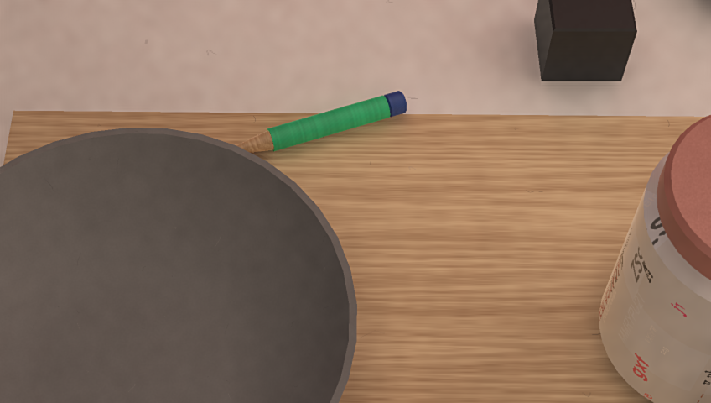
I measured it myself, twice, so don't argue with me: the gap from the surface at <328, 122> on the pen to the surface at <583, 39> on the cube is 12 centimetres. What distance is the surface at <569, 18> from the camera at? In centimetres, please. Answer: 54.2
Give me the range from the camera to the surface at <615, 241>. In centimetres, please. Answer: 52.3
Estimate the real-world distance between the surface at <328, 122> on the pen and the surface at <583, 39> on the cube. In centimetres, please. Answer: 12
